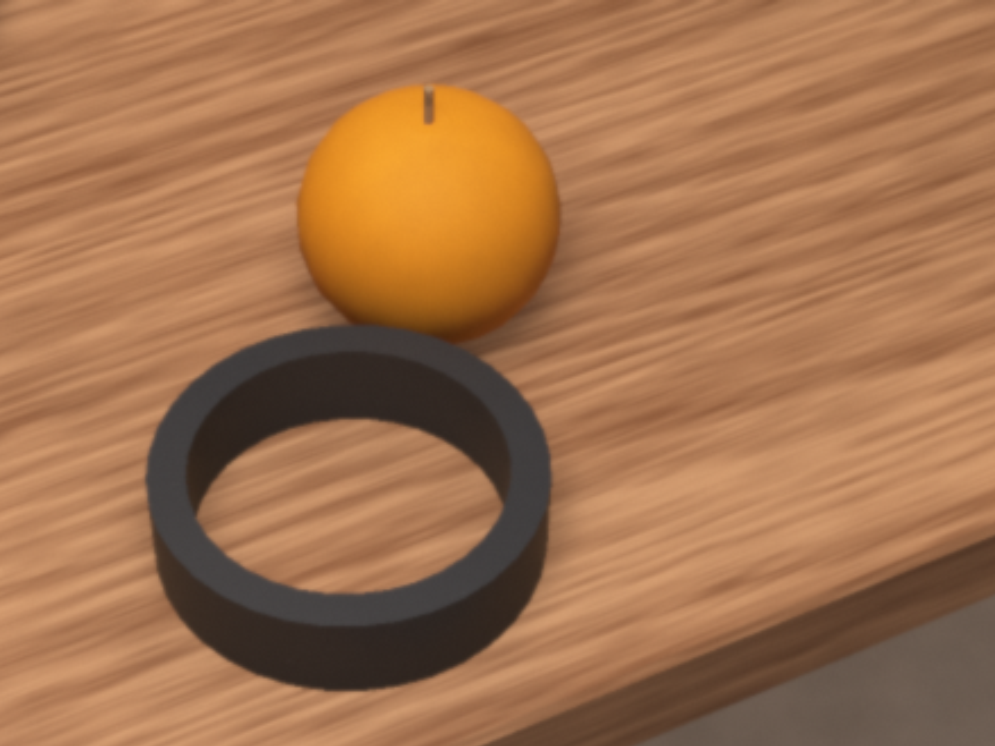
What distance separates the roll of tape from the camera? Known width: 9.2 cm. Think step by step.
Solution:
Real size: about 9.2 cm (as stated)
Opposite edges: (150, 507), (549, 507)
Apparent size = 549 - 150 = 399 px
Focal length: about 2390 px
Depth = focal length * real size / apparent size = 2390 * 9.2 / 399 = 55.1 cm
